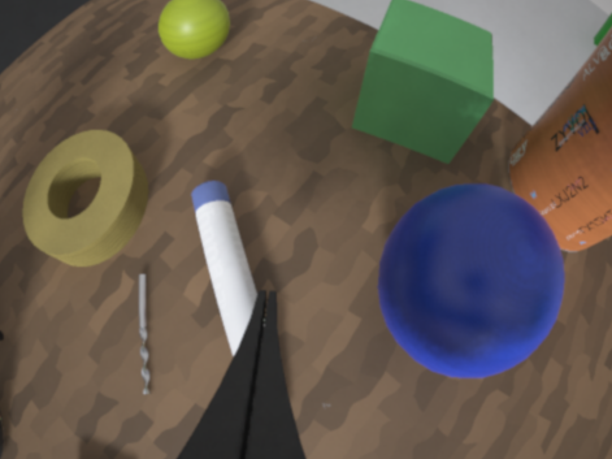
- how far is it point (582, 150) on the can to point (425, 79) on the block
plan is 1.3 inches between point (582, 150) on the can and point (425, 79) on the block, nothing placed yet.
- In the real scene, point (582, 150) on the can and point (425, 79) on the block are separated by 2.9 inches, point to point.
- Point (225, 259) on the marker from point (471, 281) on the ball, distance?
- Point (225, 259) on the marker and point (471, 281) on the ball are 3.4 inches apart.
